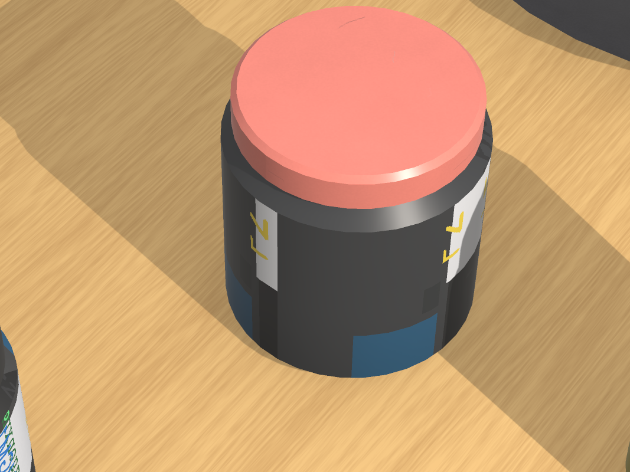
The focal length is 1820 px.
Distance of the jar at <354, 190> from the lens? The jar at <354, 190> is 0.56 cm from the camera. About 0.56 m, going by the photo. Is 0.56 cm a typo?
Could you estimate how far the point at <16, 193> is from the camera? 0.69 m
